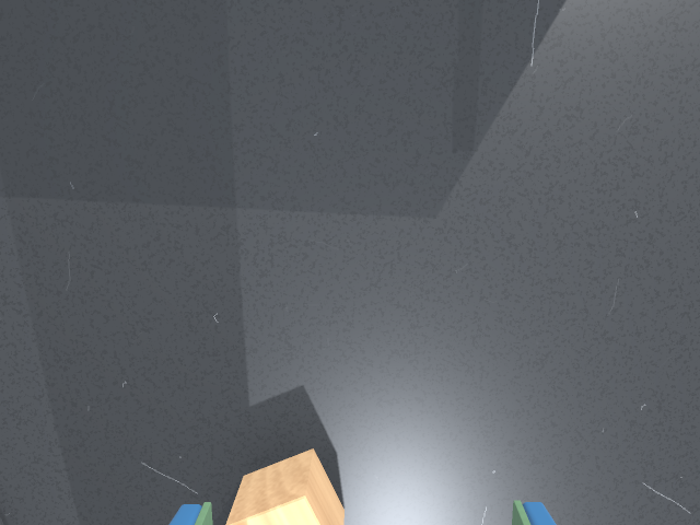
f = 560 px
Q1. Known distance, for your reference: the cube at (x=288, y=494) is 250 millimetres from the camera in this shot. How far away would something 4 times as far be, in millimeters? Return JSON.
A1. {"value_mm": 1000}

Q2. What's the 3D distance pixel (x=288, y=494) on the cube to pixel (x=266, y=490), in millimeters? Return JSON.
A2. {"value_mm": 16}

